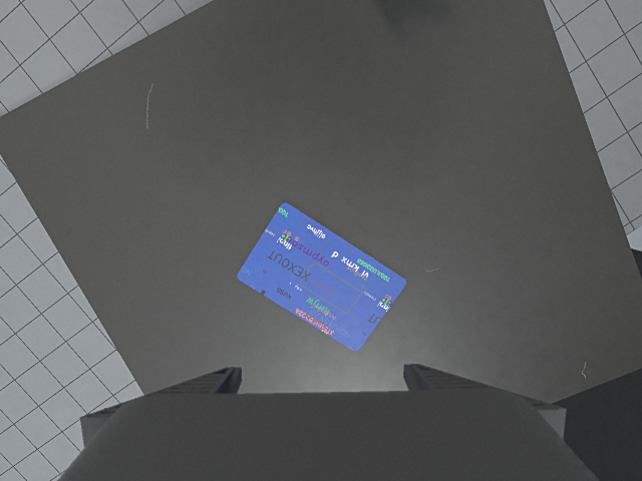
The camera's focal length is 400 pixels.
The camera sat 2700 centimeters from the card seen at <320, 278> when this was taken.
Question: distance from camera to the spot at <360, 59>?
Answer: 21.2 centimeters.

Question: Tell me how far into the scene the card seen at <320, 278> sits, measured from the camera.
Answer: It looks closer to 23.3 centimeters, so I'd double-check that 2700 centimeters.

